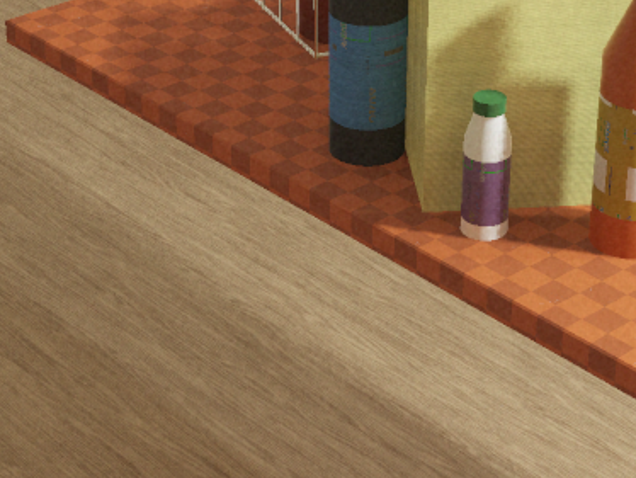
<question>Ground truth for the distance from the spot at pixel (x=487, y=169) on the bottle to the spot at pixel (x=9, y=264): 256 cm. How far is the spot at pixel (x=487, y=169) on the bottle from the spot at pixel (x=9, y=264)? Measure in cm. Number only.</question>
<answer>256</answer>
